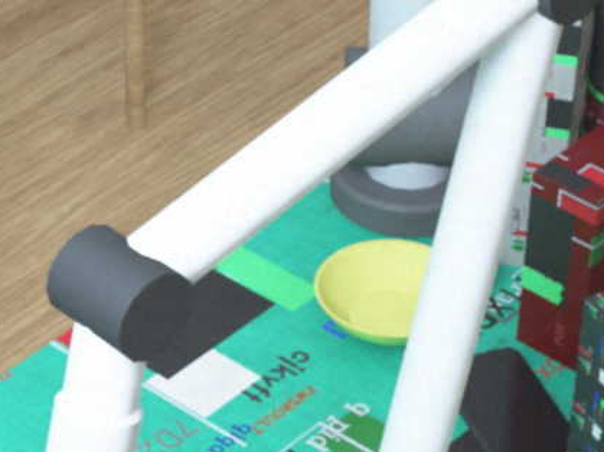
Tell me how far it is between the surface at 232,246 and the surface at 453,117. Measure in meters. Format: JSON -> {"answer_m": 0.77}
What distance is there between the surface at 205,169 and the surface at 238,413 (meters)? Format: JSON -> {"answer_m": 1.47}
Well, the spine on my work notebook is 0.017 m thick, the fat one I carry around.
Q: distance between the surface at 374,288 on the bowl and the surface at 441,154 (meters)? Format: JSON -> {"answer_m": 0.13}
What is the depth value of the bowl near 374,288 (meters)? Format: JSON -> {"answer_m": 2.26}
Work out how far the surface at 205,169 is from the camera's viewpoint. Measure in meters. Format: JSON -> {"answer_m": 3.58}
